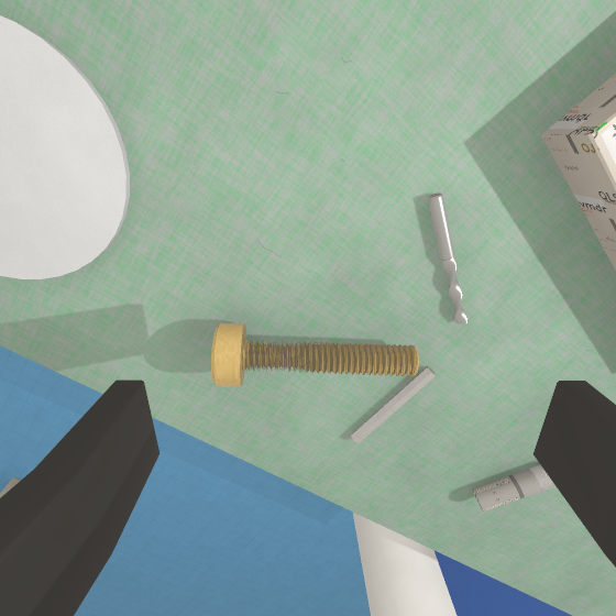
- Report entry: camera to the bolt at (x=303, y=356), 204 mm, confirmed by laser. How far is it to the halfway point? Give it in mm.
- Going by the figure you gave, it's 102 mm.
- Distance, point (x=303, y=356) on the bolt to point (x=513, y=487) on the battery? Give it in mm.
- 196 mm
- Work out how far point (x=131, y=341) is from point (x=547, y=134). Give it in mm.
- I get 243 mm.
